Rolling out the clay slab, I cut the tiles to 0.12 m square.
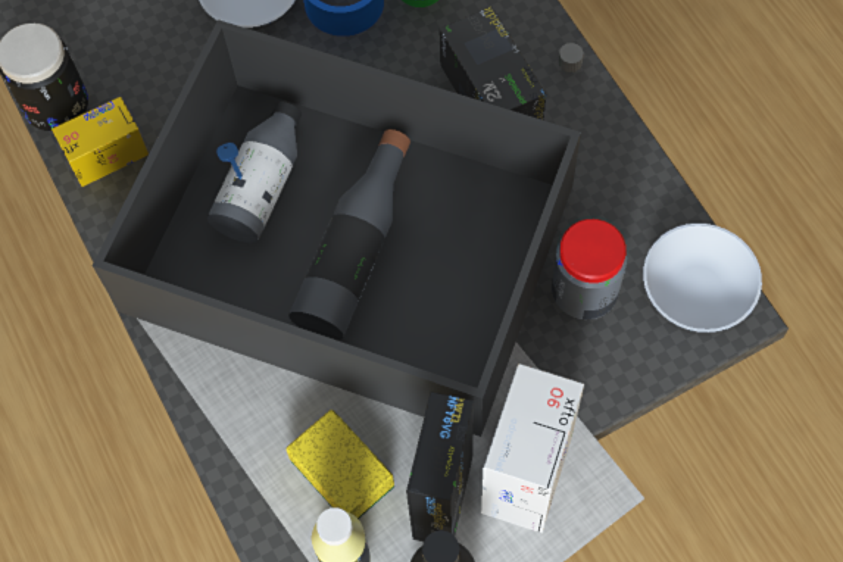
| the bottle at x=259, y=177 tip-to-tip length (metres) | 0.16 |
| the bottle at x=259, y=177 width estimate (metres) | 0.06 |
